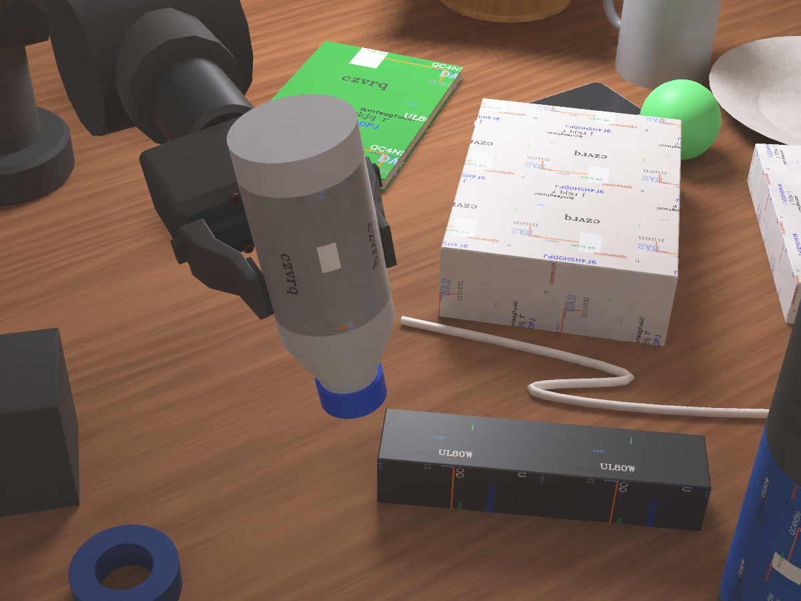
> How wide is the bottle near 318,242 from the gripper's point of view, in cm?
Just about 4.8 cm.
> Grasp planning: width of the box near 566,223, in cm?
Just about 15.8 cm.
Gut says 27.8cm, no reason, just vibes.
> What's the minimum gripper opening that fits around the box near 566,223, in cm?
Probably around 15.8 cm.
